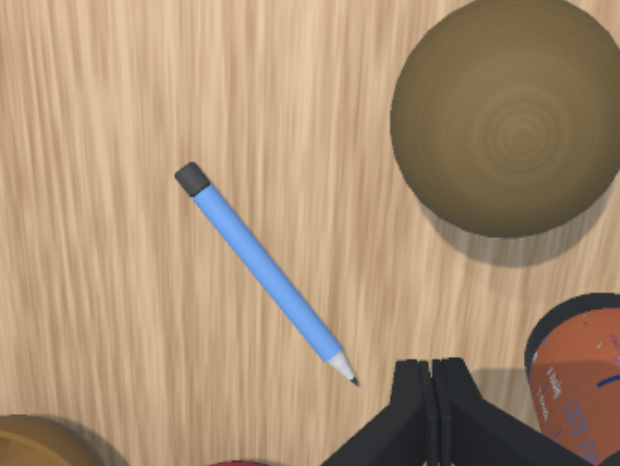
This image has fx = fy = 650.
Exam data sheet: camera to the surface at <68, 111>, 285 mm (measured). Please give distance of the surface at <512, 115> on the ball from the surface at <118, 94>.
169 mm.

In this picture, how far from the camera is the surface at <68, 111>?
285 mm.

